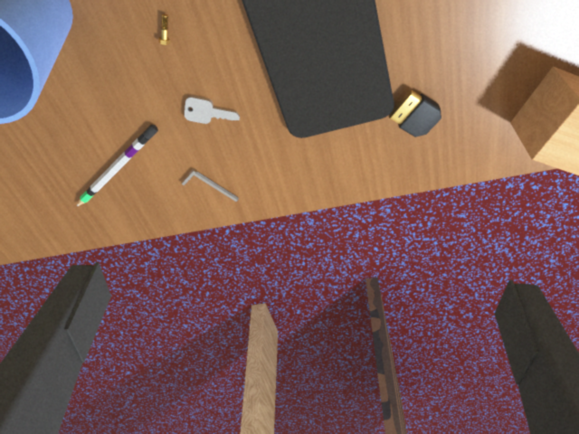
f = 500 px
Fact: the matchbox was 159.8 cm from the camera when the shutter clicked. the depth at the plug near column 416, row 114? 35 cm
